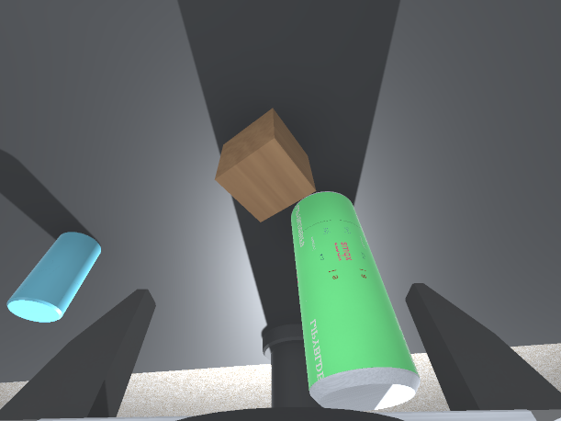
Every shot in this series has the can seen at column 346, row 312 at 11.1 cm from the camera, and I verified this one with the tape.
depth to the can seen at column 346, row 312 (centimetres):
11.1
